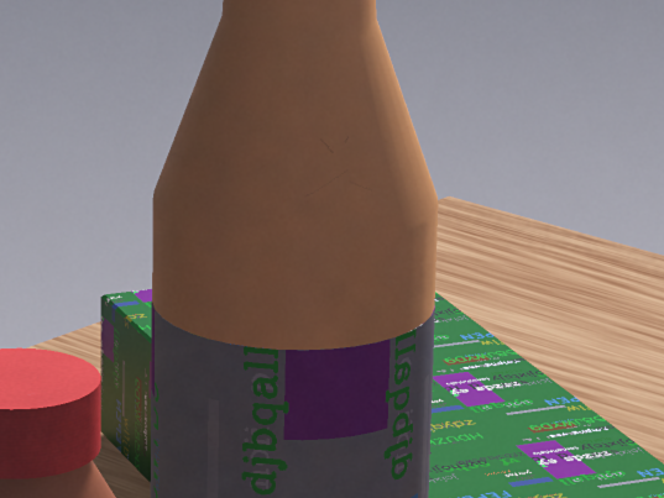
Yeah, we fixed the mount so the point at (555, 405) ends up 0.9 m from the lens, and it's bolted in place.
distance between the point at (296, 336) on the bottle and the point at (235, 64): 0.06 m
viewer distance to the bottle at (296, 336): 0.73 m
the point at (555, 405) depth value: 0.9 m
